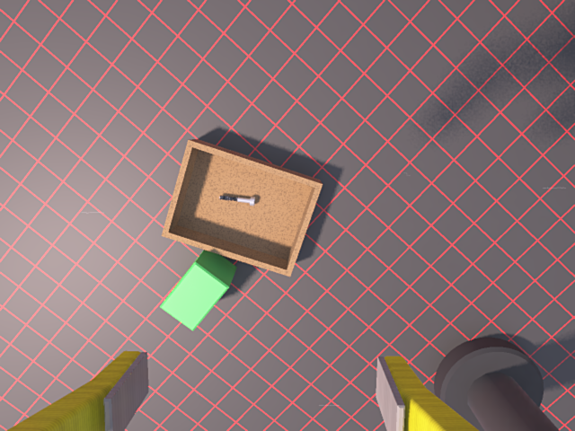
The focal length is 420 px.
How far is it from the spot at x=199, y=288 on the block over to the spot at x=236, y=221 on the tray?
about 6.6 cm
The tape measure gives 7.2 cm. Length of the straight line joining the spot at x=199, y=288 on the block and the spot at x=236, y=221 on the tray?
7.2 cm
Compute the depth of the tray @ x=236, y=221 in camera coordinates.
about 38.4 cm
